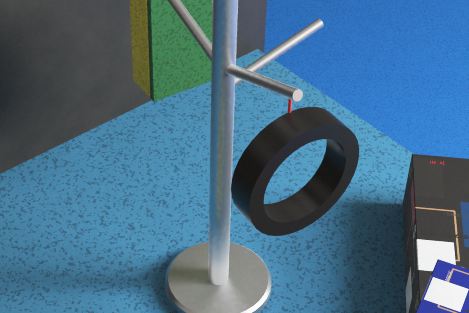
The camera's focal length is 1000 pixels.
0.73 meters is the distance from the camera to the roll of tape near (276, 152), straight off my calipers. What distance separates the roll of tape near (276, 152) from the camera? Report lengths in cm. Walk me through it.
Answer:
Depth = 73.0 cm, as given
So the depth is 73.0 cm.
